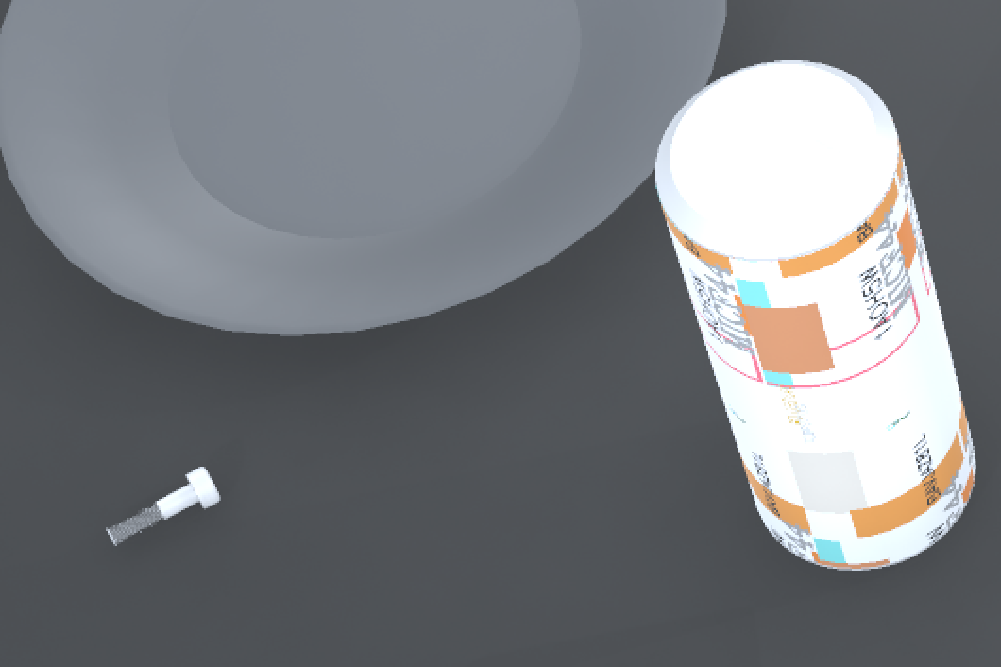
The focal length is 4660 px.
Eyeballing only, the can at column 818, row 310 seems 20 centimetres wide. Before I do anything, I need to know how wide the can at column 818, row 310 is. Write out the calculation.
Distance ≈ 102.9 cm
Opposite edges: (707, 343), (933, 287)
Apparent size = √((933 - 707)² + (343 - 287)²) = 233 px
True size = distance · apparent size / focal length = 102.9 · 233 / 4660 = 5.1 cm
